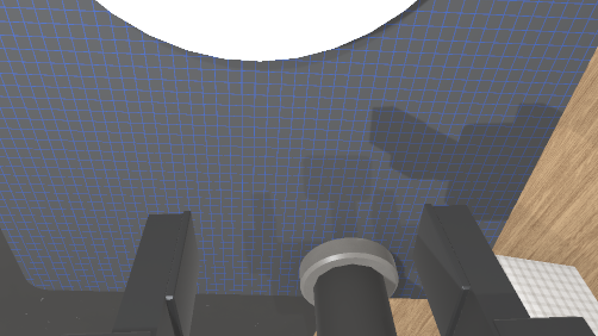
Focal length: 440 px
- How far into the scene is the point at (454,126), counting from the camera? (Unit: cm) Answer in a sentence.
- It's 32.7 centimetres away.
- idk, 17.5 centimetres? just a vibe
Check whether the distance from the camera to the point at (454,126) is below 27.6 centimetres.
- No.
